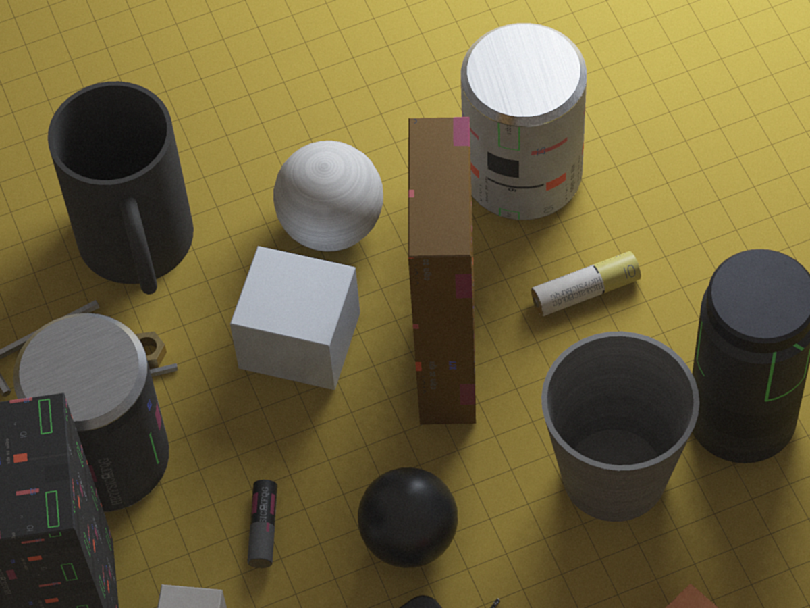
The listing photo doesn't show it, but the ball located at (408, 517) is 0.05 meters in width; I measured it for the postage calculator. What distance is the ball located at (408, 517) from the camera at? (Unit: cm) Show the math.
Real size = 5.0 cm (your figure)
Edge pixels: (358, 517), (457, 517)
Size in pixels = 457 − 358 = 99 px
Focal length ≈ 2470 px
Distance = focal length × real size ÷ size in pixels = 2470 × 5.0 ÷ 99 = 124.7 cm
